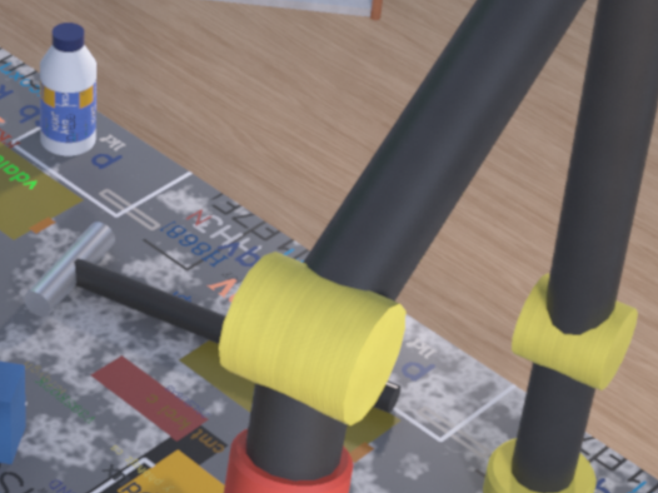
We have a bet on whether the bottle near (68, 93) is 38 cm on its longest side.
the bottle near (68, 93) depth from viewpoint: 191 cm
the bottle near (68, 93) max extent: 13 cm
